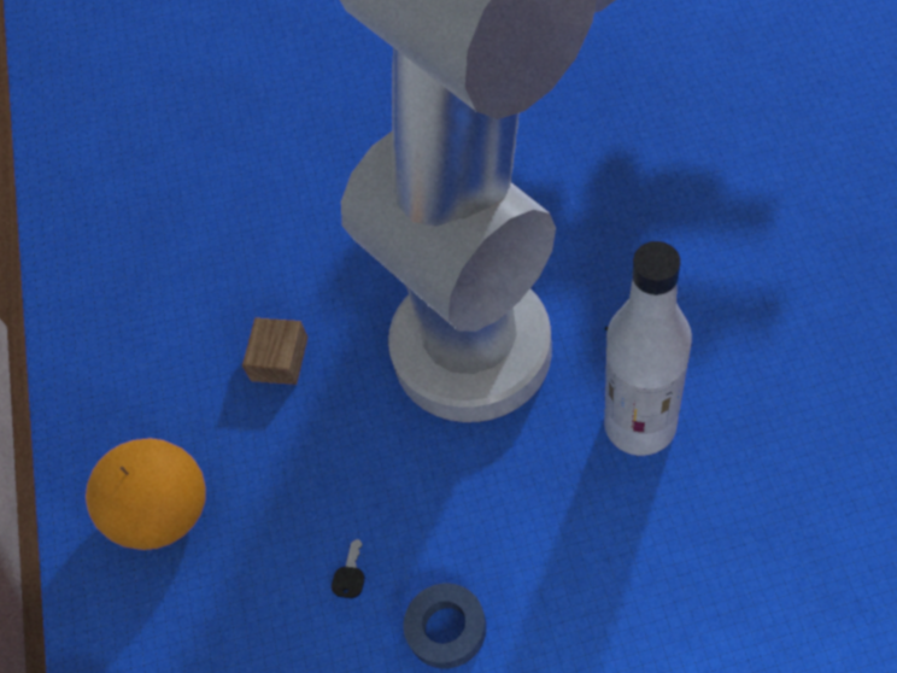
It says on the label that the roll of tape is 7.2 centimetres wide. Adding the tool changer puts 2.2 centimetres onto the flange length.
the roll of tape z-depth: 95.9 centimetres
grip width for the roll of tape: 7.2 centimetres
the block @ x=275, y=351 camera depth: 106.7 centimetres
